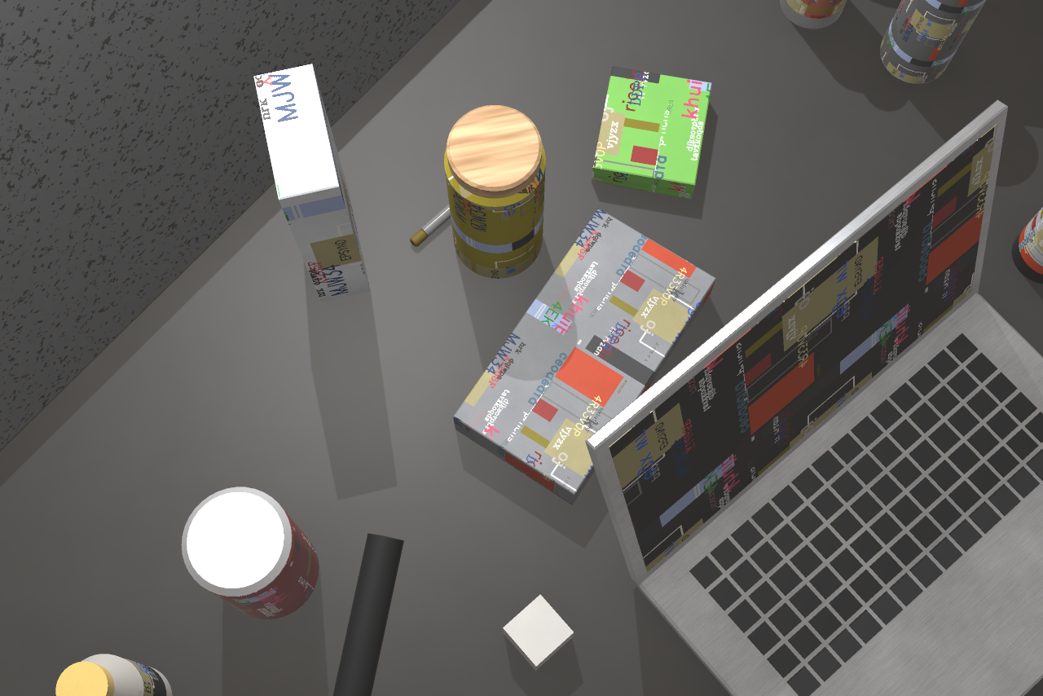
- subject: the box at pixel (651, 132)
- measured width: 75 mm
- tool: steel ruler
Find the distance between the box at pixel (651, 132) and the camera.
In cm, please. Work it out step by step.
Real size ≈ 7.5 cm (as stated)
Opposite edges: (601, 124), (702, 141)
Size in the image = √((702 − 601)² + (141 − 124)²) = 102 px
Focal length ≈ 1340 px
Distance from the camera = focal length × real size ÷ size in the image = 1340 × 7.5 ÷ 102 = 98.5 cm
